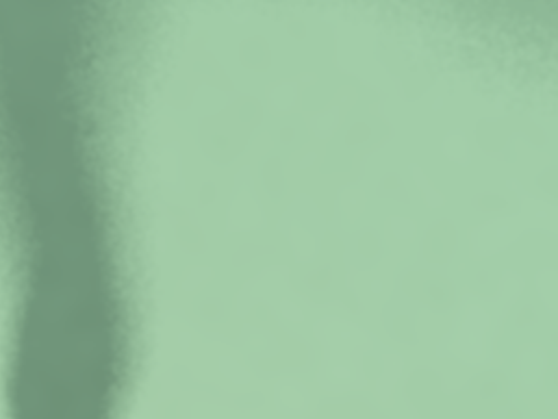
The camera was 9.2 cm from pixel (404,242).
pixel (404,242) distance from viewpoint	9.2 cm
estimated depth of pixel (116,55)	8.7 cm
